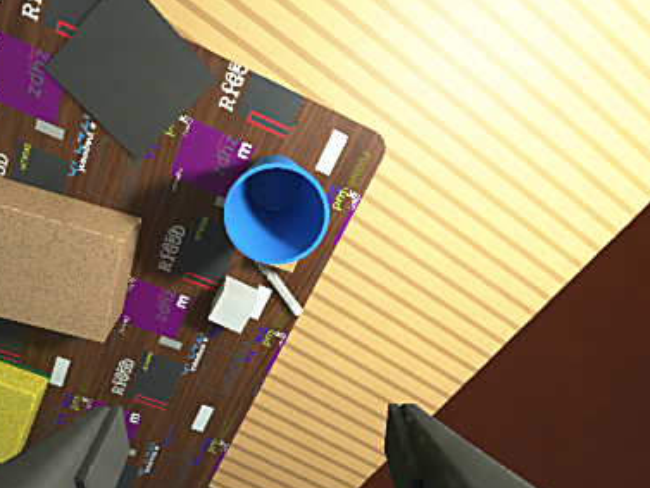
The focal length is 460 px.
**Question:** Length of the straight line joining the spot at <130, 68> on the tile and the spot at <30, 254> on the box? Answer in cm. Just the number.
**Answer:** 17.5

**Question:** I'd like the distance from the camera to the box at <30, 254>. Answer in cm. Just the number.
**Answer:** 35.7

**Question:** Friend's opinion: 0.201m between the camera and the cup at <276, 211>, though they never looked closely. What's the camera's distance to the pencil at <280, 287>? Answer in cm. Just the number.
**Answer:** 45

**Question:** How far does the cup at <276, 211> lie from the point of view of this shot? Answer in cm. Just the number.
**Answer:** 42.6

